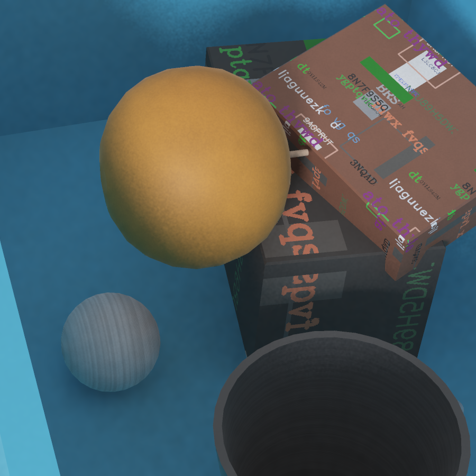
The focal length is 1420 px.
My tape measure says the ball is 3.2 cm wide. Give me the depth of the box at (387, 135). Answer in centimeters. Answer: 44.6 cm
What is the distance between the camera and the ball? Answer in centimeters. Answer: 44.9 cm
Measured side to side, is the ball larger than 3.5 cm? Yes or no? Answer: no
